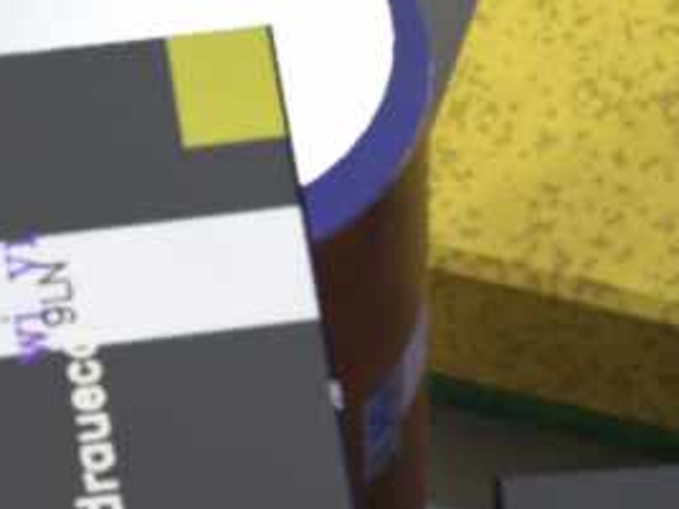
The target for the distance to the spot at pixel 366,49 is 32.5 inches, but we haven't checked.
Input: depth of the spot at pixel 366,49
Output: It's 25.2 inches away.
